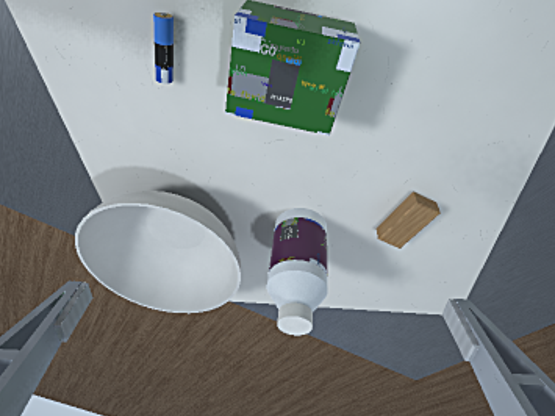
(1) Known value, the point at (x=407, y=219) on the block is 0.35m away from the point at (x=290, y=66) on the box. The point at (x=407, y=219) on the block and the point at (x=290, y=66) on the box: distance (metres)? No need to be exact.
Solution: 0.35
